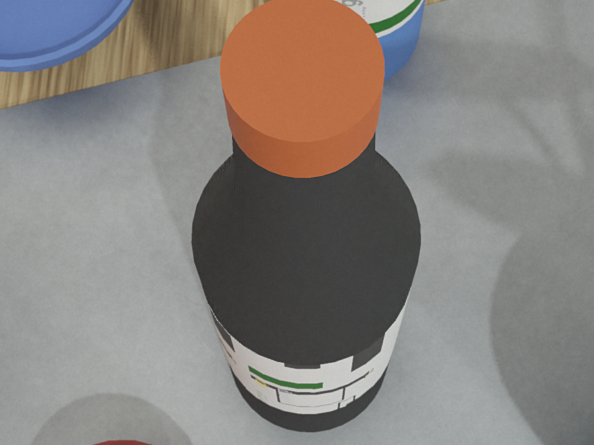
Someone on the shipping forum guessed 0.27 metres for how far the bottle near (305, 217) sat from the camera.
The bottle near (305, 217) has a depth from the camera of 0.23 metres.
